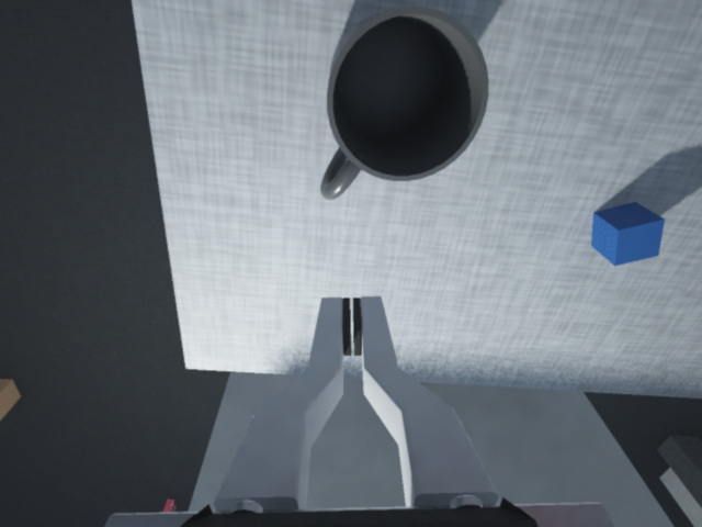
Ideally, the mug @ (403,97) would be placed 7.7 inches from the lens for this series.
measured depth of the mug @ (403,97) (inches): 10.4
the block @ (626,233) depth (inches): 11.5
